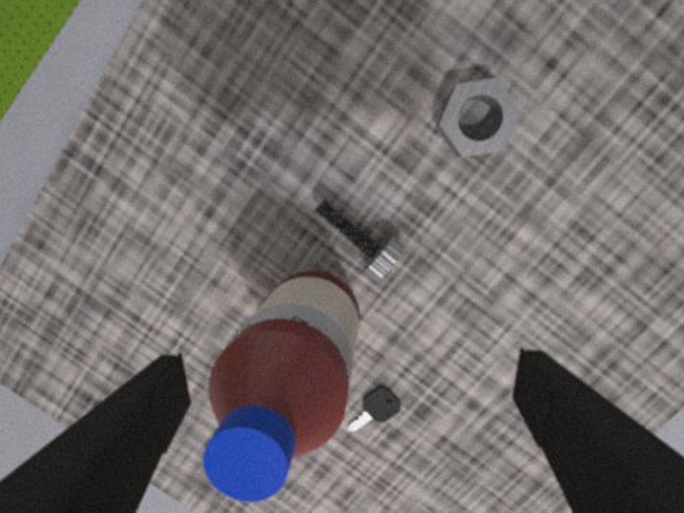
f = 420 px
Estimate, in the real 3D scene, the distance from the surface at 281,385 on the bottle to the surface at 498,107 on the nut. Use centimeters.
18 cm
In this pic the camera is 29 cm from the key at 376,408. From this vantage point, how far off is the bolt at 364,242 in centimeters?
25 cm
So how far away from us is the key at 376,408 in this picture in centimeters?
29 cm
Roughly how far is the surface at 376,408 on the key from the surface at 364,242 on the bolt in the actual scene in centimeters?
12 cm
